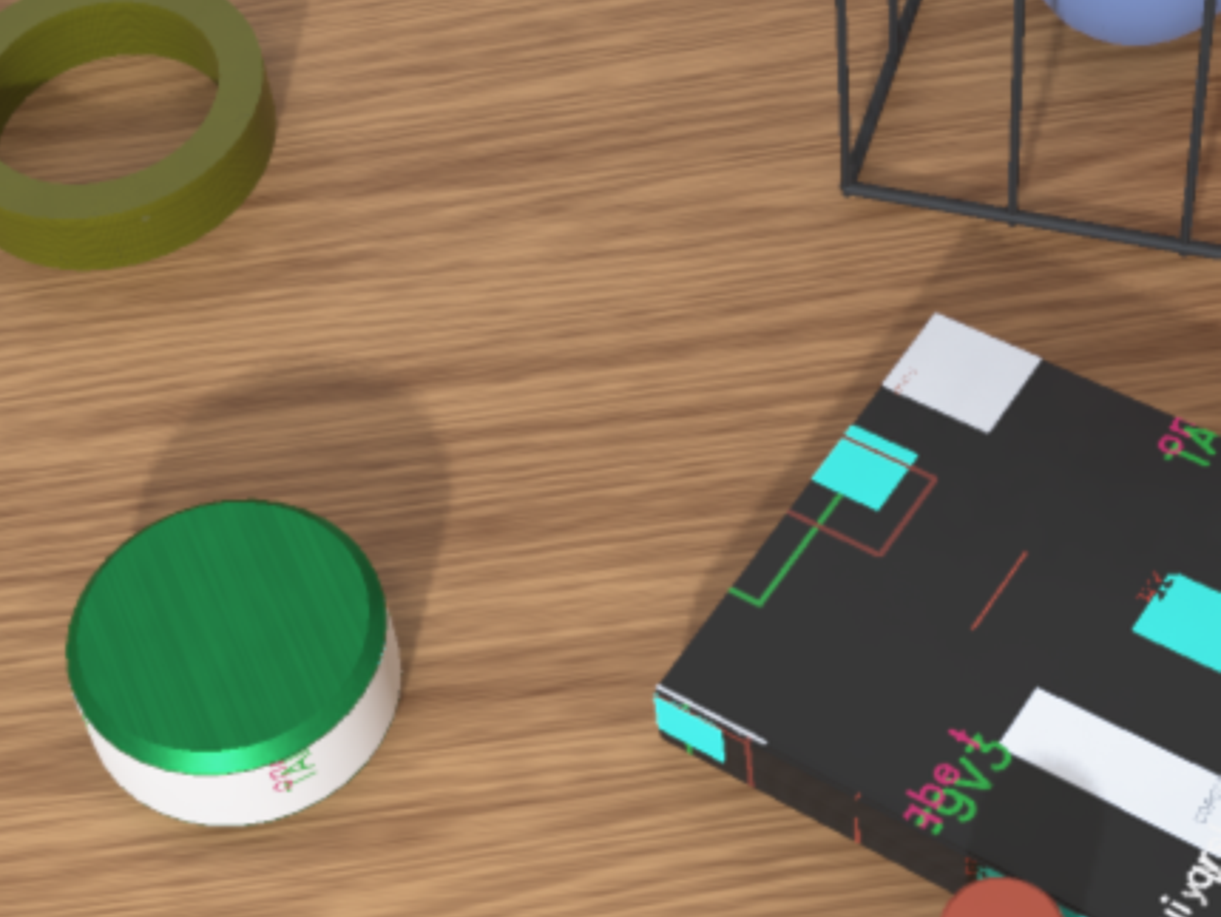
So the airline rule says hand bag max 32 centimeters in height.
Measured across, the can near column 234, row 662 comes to 8 centimeters.
